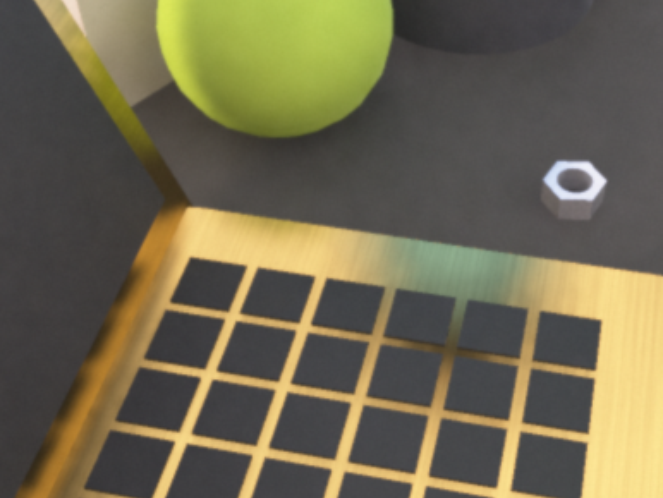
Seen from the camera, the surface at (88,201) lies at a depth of 27.3 cm.
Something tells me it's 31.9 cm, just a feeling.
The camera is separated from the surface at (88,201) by 27.3 cm.
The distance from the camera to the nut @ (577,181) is 32.5 cm.
